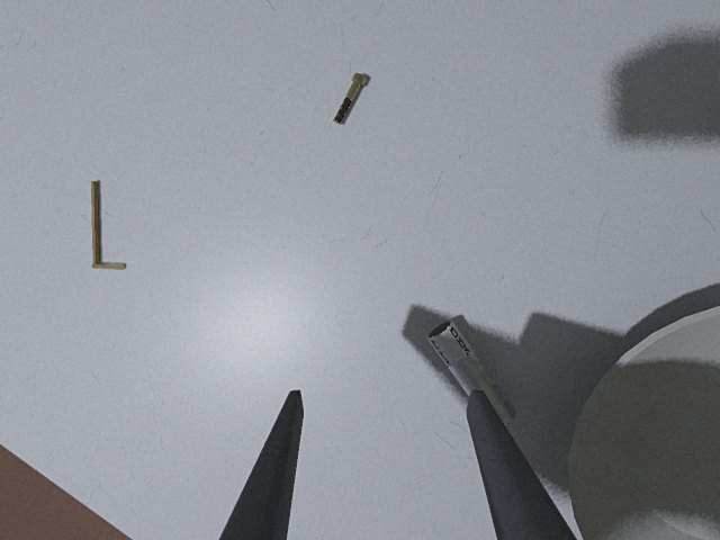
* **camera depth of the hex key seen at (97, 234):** 20.1 cm
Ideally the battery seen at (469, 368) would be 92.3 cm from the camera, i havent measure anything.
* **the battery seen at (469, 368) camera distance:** 16.1 cm
